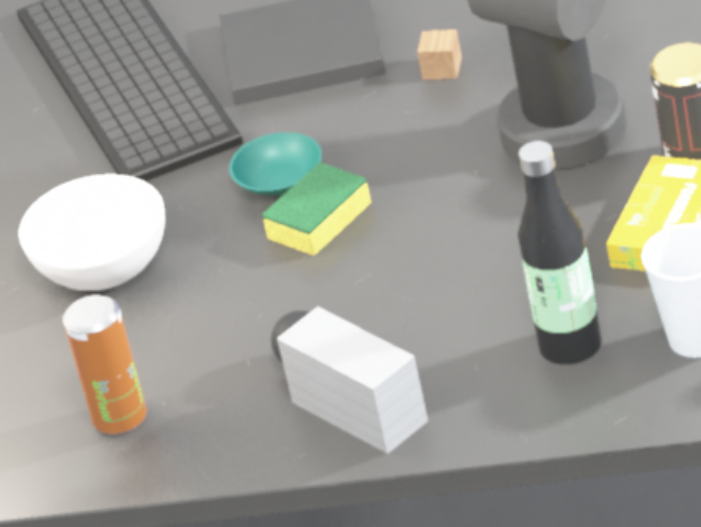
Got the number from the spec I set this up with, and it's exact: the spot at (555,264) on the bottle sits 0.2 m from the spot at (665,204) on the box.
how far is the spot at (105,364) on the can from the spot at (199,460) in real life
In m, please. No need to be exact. I get 0.1 m.
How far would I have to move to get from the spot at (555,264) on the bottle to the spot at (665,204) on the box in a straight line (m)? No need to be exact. 0.2 m, going by the figure you gave.
